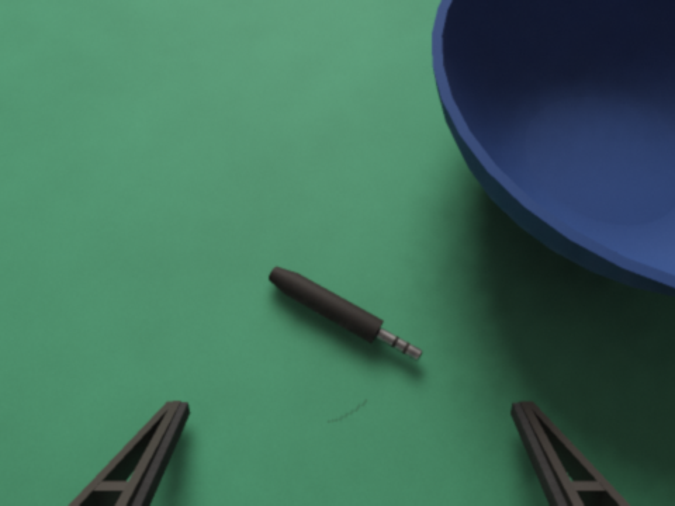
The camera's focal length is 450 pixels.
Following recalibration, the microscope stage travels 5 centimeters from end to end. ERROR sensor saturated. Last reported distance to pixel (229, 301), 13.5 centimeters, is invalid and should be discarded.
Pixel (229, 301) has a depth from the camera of 13.8 centimeters.
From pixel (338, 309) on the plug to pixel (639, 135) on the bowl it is 13.2 centimeters.
